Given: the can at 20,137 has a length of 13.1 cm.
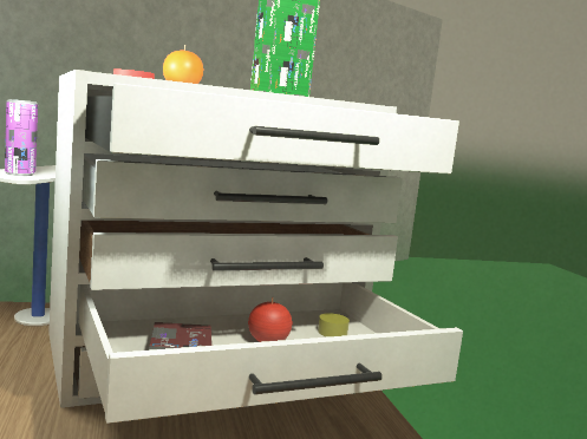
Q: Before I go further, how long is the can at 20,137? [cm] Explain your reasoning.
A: Actual size ~ 13.1 cm (from the question)
There's nothing to calculate: the length is 13.1 cm.
